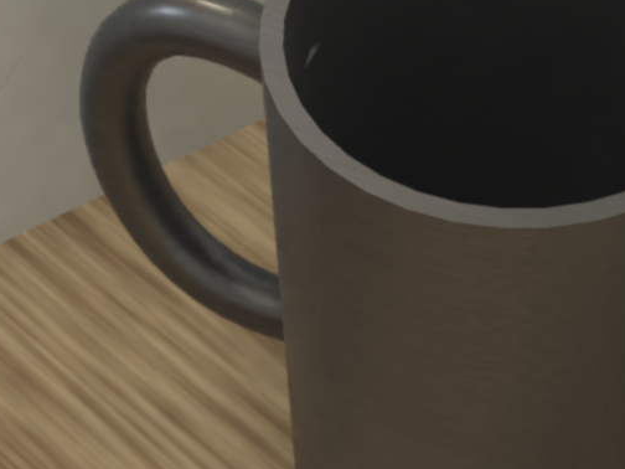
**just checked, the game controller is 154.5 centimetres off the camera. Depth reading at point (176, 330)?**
39 centimetres

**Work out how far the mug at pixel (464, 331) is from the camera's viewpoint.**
28.7 centimetres

